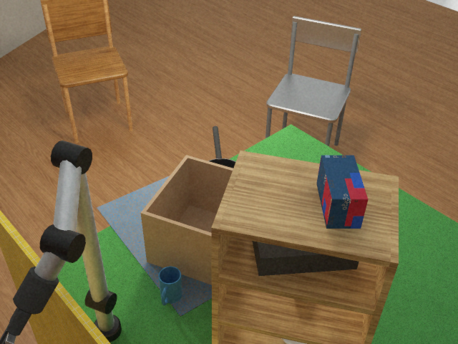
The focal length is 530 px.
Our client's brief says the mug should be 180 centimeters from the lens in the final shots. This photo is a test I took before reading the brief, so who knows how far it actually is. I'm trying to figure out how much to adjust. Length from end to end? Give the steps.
Depth ≈ 158.2 cm
Endpoints: (168, 266), (172, 303)
Span in pixels = √((172 - 168)² + (303 - 266)²) = 37 px
Real span = depth × span in pixels / focal length = 158.2 × 37 / 530 = 11.0 cm
